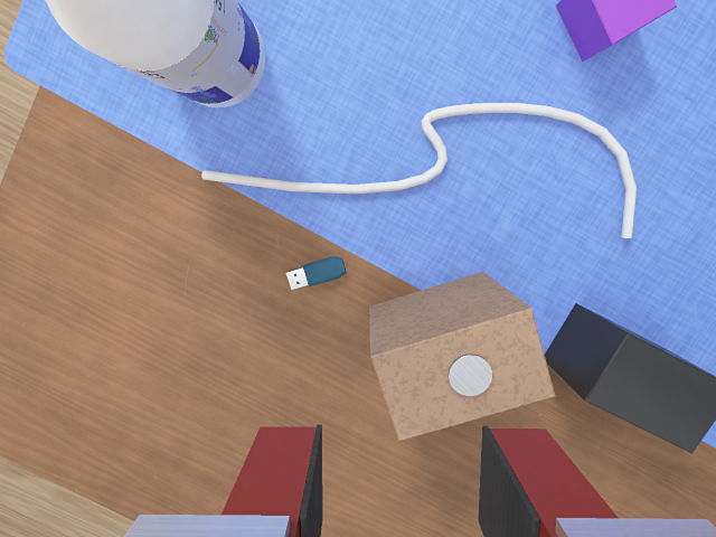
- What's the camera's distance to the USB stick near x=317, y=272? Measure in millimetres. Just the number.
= 298
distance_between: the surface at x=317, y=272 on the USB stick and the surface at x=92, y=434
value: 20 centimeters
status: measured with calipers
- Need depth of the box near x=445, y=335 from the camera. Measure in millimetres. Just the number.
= 215
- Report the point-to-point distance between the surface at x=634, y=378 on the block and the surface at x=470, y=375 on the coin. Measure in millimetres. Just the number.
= 99
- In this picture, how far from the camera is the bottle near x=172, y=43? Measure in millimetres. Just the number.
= 175
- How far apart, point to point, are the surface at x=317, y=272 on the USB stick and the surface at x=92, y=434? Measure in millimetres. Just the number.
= 200
